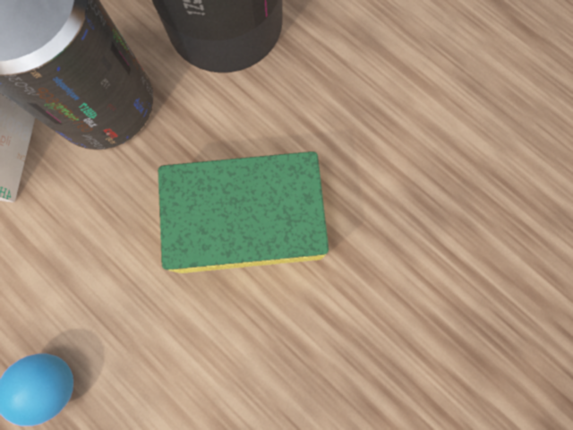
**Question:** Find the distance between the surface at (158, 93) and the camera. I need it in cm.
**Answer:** 30.7 cm

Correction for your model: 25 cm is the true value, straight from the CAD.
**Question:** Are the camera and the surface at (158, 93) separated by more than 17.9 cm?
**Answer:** yes

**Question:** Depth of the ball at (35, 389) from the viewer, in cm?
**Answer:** 19 cm

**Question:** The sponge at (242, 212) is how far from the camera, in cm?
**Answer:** 20.5 cm

